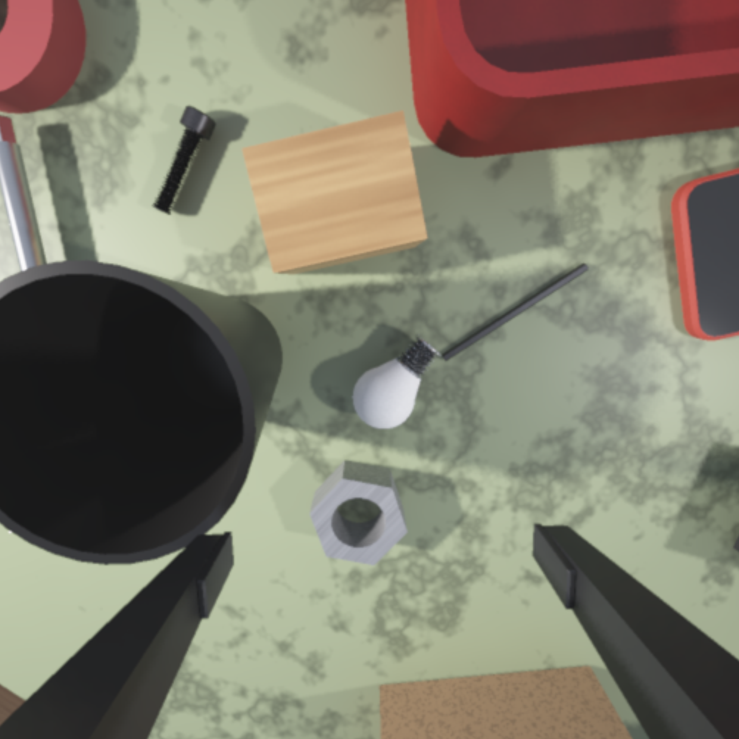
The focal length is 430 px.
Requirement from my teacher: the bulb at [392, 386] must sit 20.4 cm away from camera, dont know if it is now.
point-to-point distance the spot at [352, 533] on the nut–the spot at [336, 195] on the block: 15 cm.
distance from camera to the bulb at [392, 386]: 17.7 cm.
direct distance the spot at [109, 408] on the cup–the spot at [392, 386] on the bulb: 10.6 cm.
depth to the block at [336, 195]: 14.5 cm.
